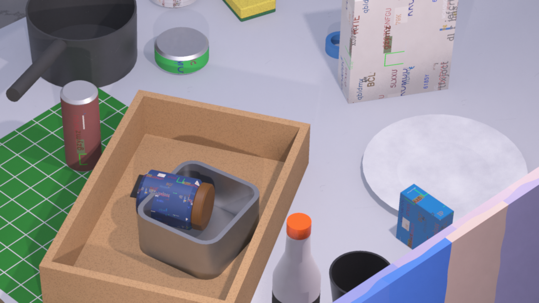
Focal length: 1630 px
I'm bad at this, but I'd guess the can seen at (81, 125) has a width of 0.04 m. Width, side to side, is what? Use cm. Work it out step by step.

Distance ~ 230.9 cm
Edges: (62, 127), (100, 124)
Apparent span = sqrt((100 - 62)**2 + (127 - 124)**2) = 38 px
Physical span = distance * apparent span / focal length = 230.9 * 38 / 1630 = 5.4 cm
